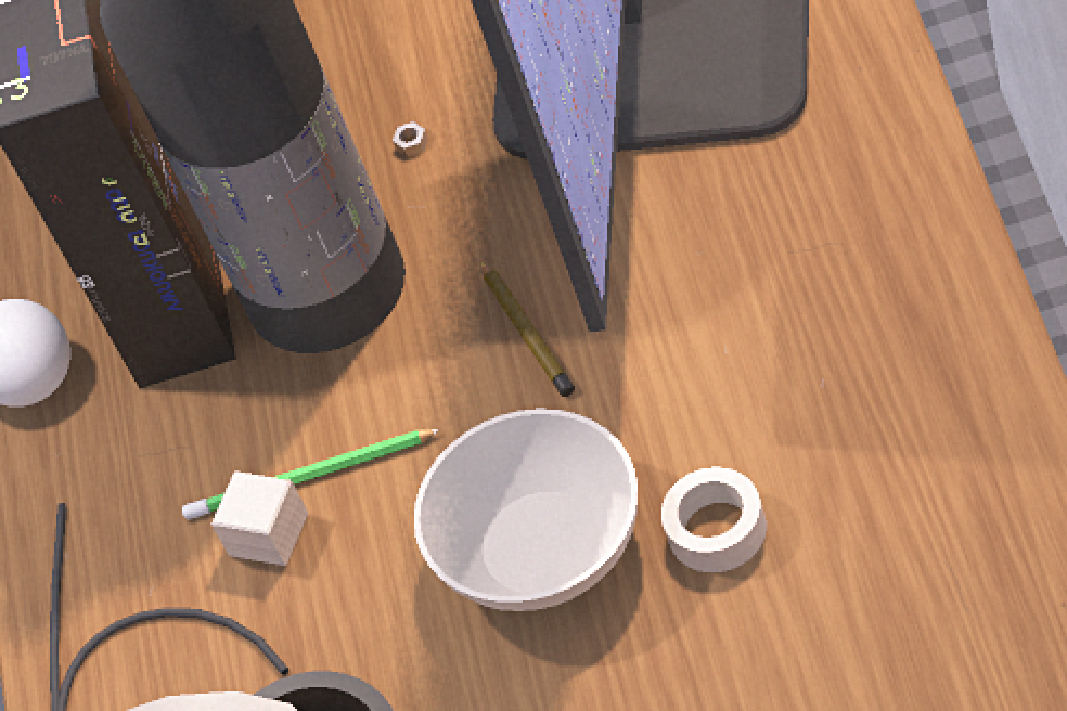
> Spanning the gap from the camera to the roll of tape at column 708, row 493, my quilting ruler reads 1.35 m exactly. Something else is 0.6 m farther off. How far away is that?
1.95 m
